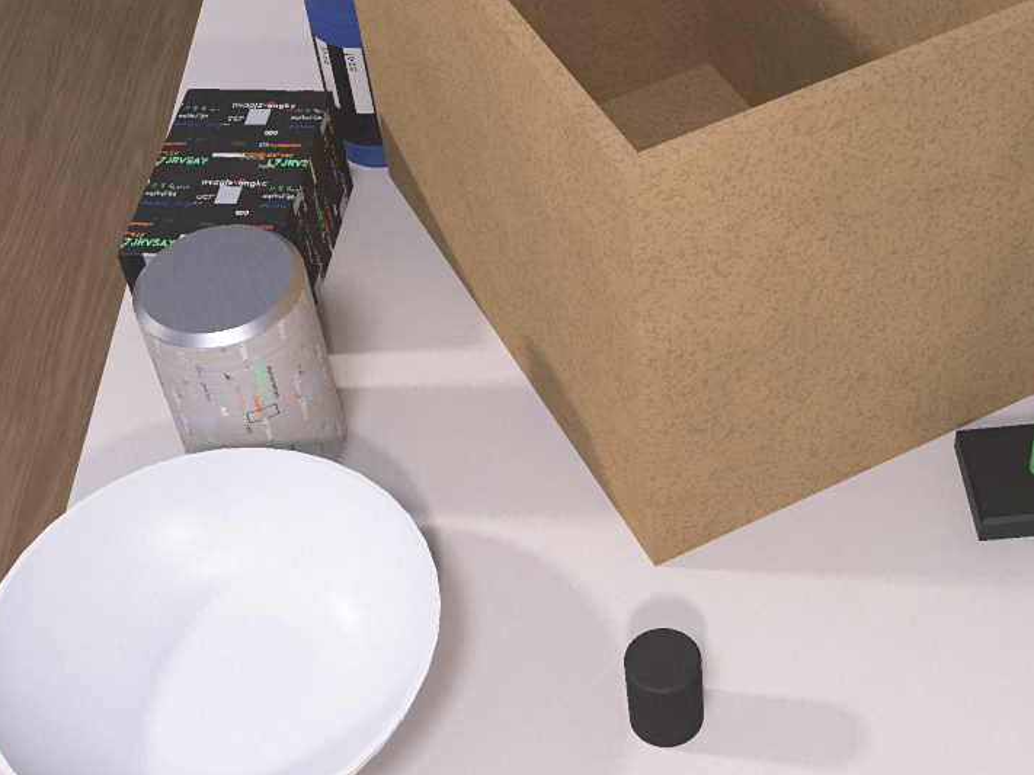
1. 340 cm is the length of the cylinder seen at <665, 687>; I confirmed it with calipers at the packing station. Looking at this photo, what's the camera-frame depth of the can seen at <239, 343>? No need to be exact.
Somewhere near 73 cm.
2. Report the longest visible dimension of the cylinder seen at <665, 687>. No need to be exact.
It looks closer to 5 cm, so I'd double-check that 340 cm.
